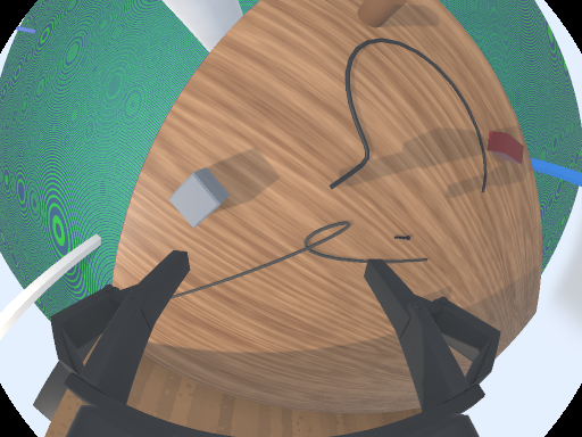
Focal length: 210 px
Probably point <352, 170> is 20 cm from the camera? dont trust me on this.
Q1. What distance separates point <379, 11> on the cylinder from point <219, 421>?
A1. They're about 59.8 cm apart.

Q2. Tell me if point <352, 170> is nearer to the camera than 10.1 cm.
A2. no

